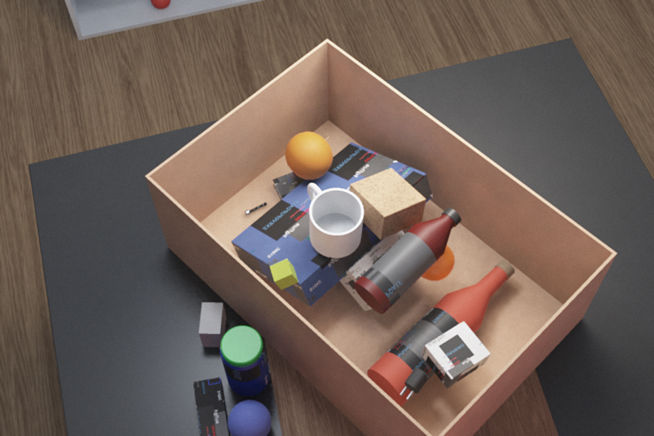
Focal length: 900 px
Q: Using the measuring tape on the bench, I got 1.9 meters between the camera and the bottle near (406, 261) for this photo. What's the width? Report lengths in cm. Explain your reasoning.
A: Distance = 190.0 cm (as stated)
Endpoints: (396, 242), (425, 271)
Span in pixels = √((425 − 396)² + (271 − 242)²) = 41 px
Physical span = distance × span in pixels / focal length = 190.0 × 41 / 900 = 8.7 cm
